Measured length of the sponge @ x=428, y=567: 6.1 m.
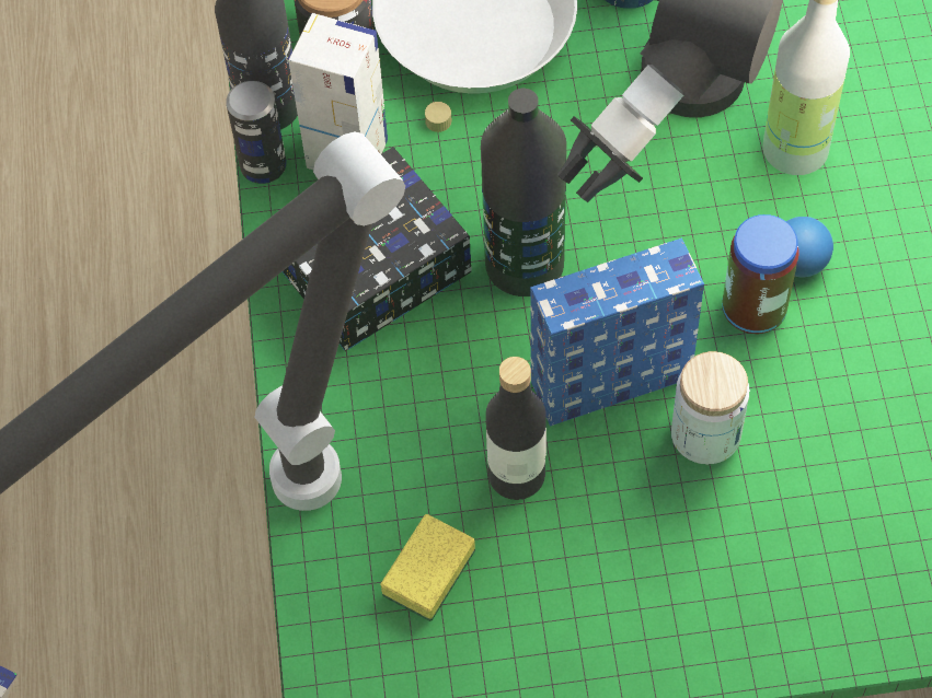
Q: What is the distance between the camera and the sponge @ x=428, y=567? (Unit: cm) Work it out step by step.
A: 6.1 m can't be right, so I'll go by the picture.
True span: about 9.5 cm
Opposite edges: (403, 606), (452, 527)
Span in pixels = sqrt((452 - 403)^2 + (606 - 527)^2) = 93 px
Focal length: about 2120 px
Distance = focal length * true span / span in pixels = 2120 * 9.5 / 93 = 216.6 cm
